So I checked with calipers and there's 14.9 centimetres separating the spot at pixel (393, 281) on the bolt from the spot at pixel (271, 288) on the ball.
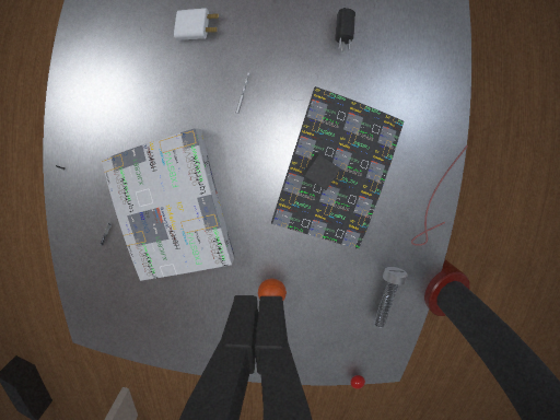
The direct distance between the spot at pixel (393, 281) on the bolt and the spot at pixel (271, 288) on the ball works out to 14.9 centimetres.
